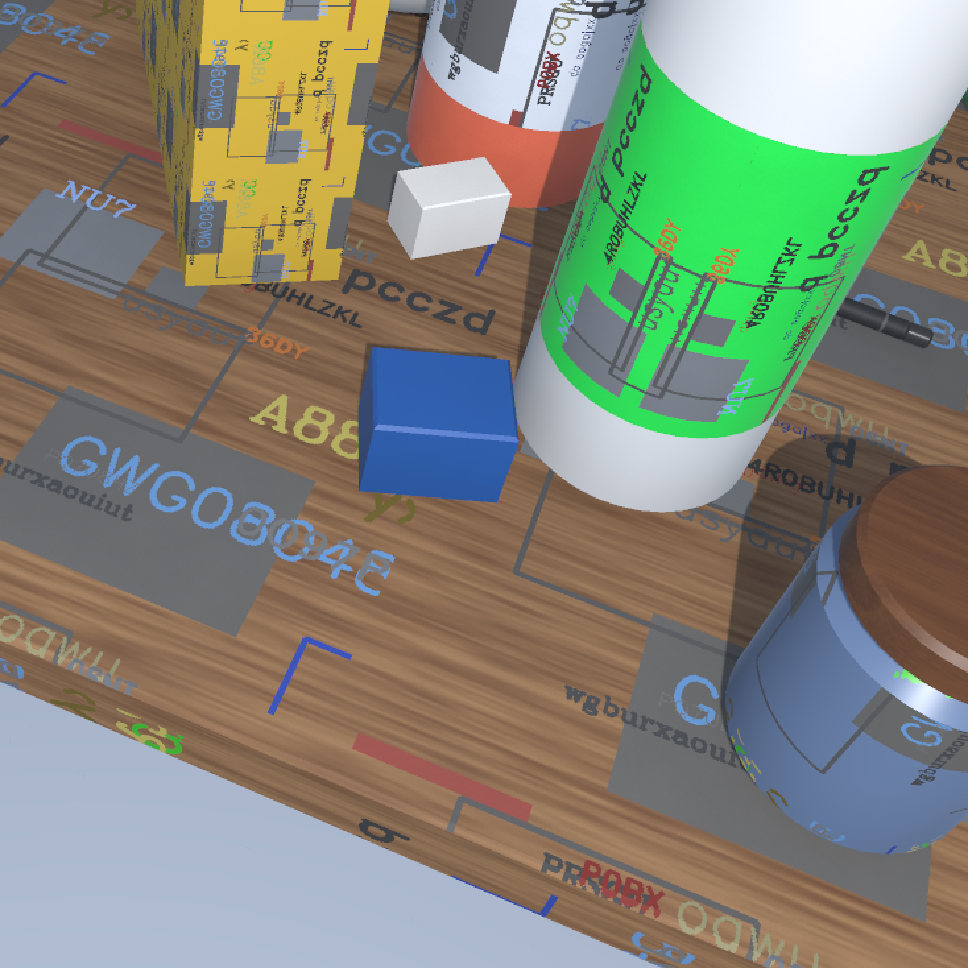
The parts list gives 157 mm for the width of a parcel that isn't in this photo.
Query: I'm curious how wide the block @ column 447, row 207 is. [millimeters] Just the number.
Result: 34
